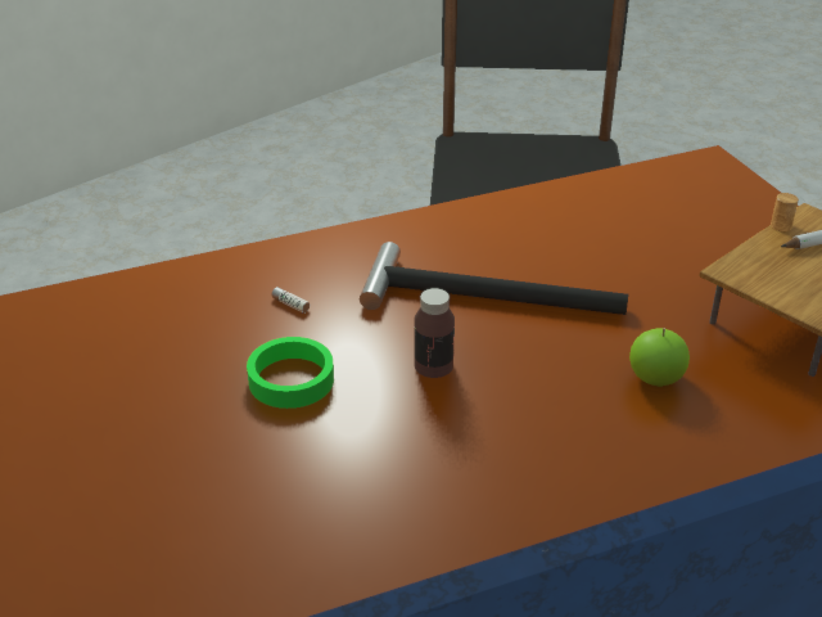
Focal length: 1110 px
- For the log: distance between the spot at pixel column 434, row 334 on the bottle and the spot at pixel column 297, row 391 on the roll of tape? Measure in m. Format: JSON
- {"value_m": 0.158}
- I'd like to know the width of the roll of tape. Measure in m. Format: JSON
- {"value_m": 0.091}
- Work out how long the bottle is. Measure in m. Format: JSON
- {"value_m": 0.1}
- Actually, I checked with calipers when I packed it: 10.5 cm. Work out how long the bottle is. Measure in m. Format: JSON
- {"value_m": 0.105}
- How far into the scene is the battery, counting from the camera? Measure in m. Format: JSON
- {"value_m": 1.383}
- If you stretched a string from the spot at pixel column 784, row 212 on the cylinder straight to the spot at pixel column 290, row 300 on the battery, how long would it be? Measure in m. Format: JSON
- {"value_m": 0.62}
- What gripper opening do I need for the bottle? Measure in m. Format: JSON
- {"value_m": 0.043}
